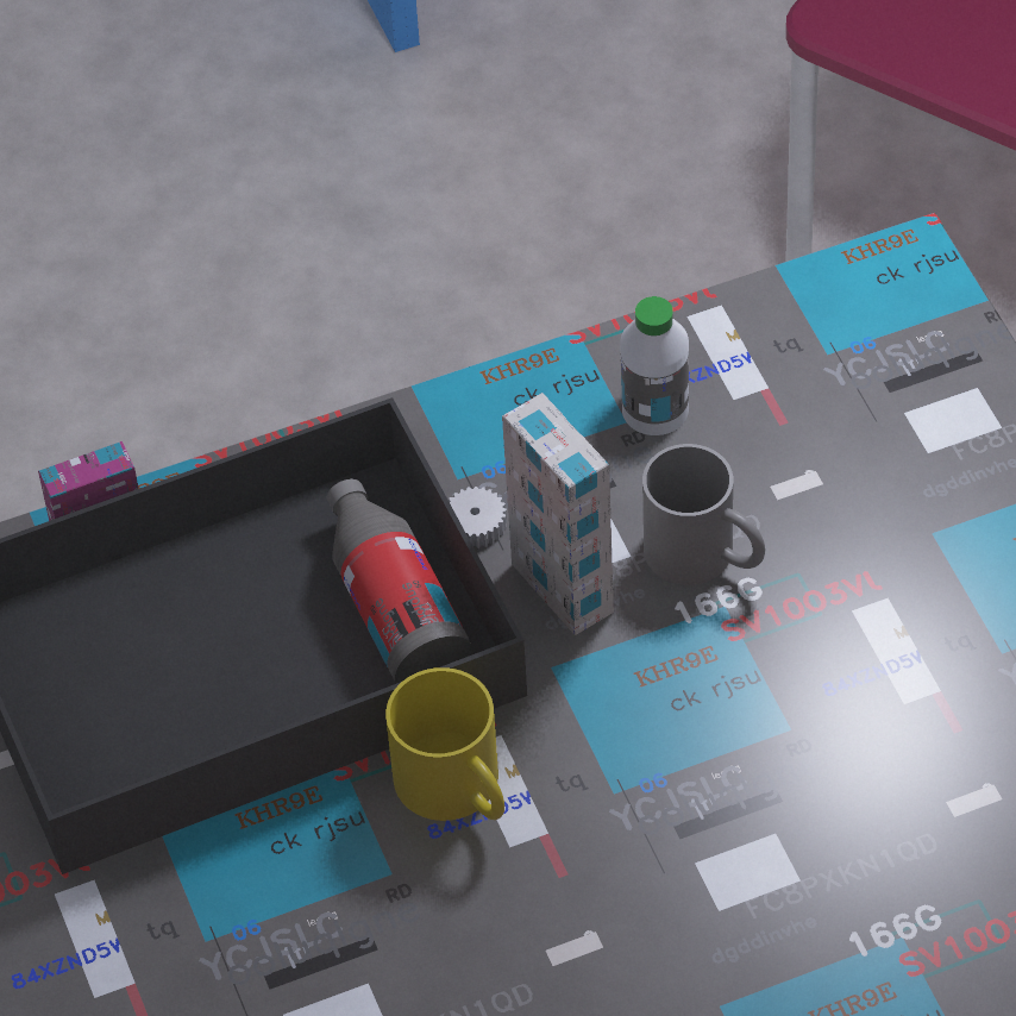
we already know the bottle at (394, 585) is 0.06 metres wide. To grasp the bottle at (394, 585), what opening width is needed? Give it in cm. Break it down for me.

Physical size ≈ 6.0 cm (from the question)
No estimate is needed, so the answer is 6.0 cm.
